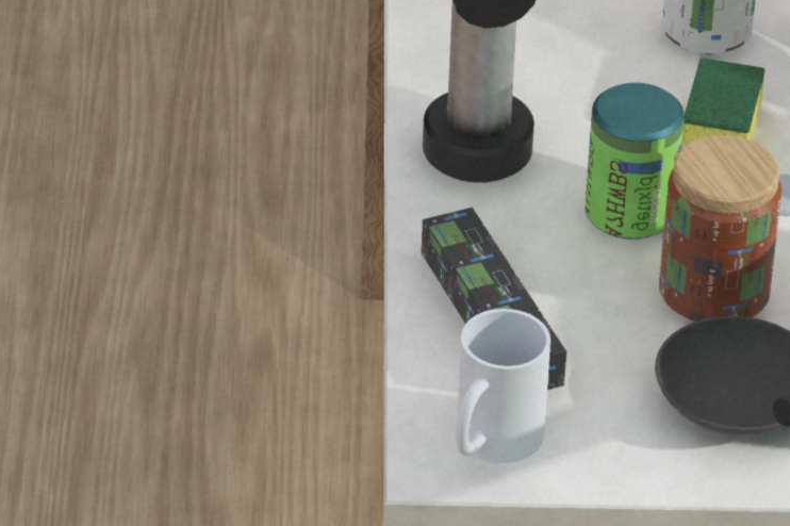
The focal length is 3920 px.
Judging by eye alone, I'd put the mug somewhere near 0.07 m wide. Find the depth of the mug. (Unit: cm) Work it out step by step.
Physical size ≈ 6.5 cm
Endpoints: (459, 383), (546, 388)
Size in the image = √((546 - 459)² + (388 - 383)²) = 87 px
Depth = focal length × physical size / size in the image = 3920 × 6.5 / 87 = 292.9 cm
